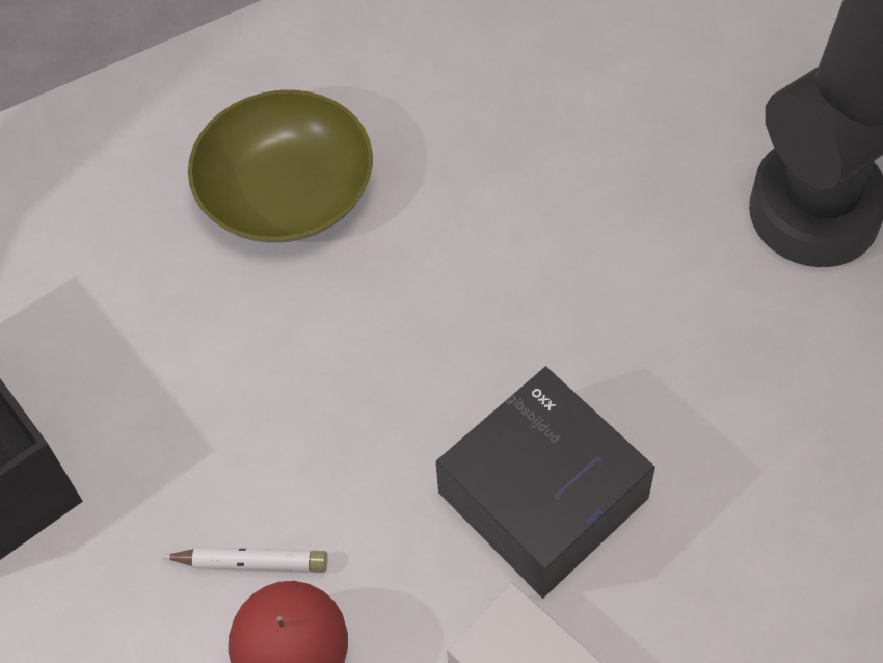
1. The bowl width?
125 mm
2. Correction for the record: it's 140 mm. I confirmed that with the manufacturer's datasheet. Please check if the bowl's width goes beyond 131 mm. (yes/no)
yes
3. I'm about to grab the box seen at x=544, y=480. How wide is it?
109 mm
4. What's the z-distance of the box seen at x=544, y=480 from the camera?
948 mm
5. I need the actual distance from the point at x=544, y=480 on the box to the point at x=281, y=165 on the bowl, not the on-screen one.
351 mm
